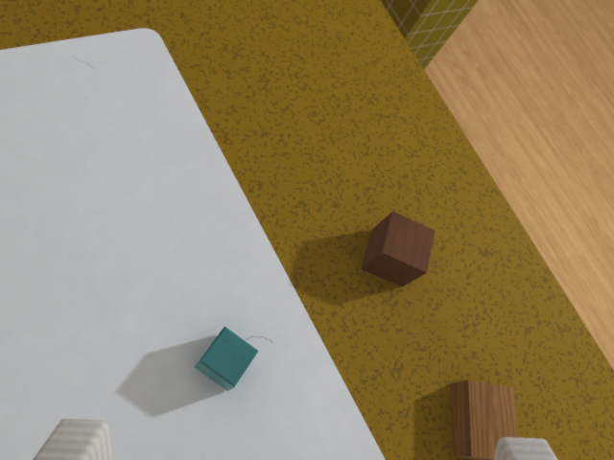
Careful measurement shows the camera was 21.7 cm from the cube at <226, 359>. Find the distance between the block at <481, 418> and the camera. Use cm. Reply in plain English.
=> 25.1 cm.
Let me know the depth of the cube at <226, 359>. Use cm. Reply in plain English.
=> Based on your figure, 21.7 cm.
